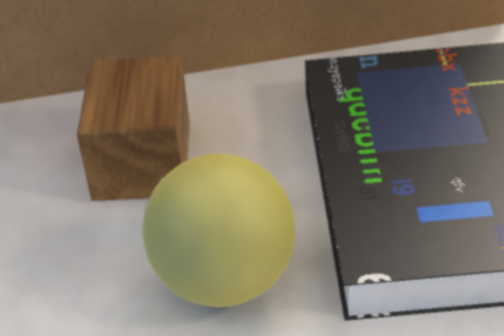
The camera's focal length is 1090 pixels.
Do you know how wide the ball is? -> 5.4 centimetres.
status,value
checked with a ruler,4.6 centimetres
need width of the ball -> 4.6 centimetres.
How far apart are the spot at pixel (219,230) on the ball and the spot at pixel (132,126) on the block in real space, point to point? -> 6.9 centimetres.
